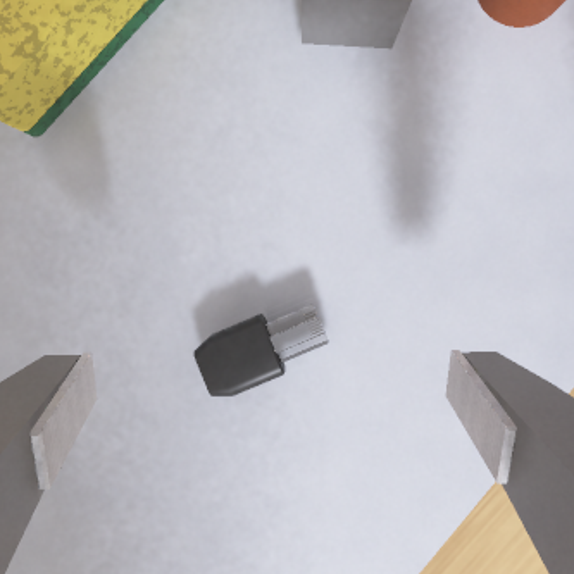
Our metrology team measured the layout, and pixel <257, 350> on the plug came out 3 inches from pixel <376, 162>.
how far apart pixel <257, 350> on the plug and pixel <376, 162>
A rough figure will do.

3 inches

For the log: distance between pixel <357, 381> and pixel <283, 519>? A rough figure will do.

2 inches

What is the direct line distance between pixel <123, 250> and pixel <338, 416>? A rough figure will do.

4 inches

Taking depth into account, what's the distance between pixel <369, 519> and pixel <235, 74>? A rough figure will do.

6 inches

